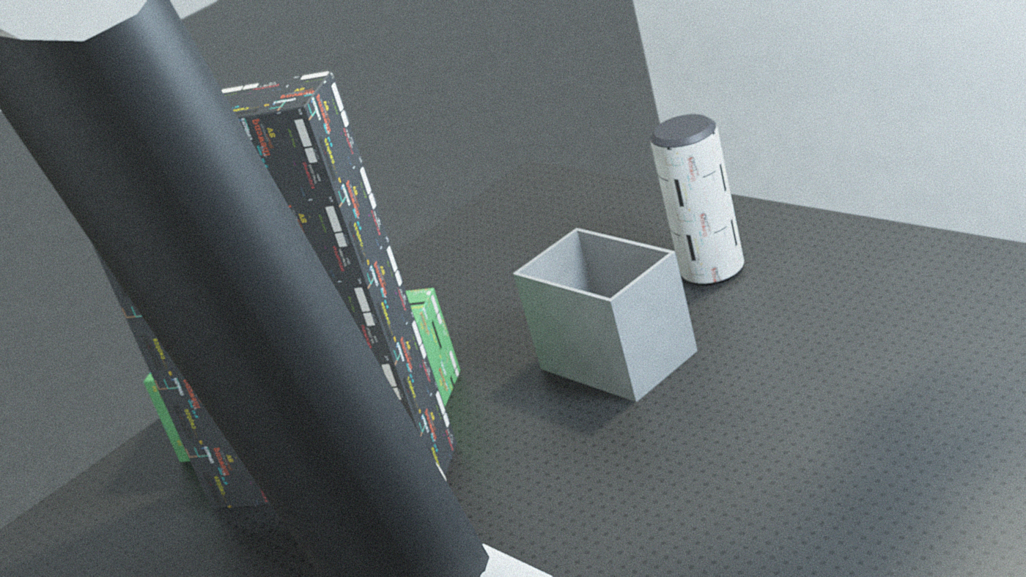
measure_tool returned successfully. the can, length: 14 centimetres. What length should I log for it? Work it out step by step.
Actual span = 14.0 cm (as stated)
There's nothing to calculate: the length is 14.0 cm.
